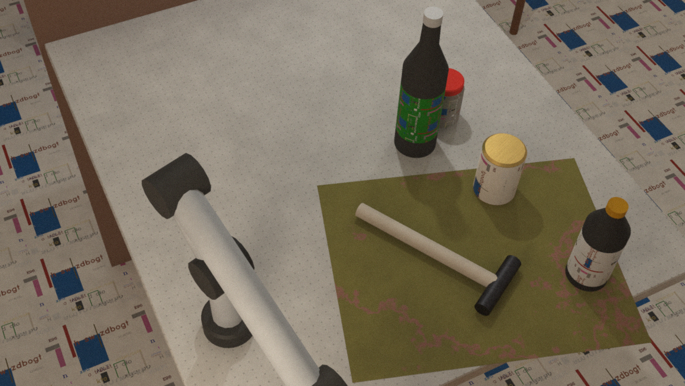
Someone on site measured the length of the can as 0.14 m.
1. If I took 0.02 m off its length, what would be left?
0.12 m
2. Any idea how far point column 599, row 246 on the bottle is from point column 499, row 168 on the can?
0.23 m
